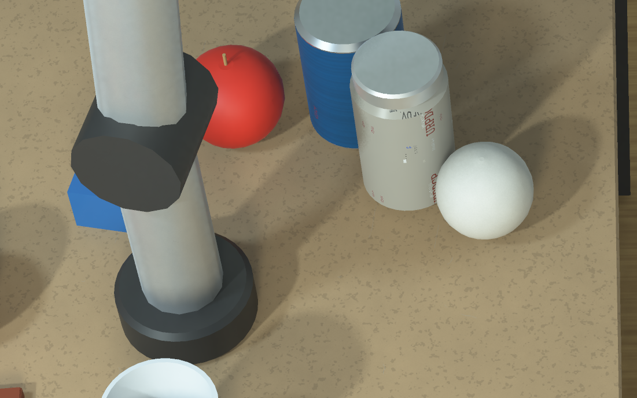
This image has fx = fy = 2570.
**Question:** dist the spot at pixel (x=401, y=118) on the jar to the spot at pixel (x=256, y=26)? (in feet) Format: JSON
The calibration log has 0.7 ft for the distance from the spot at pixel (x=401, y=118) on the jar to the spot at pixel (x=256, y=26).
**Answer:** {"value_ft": 0.7}

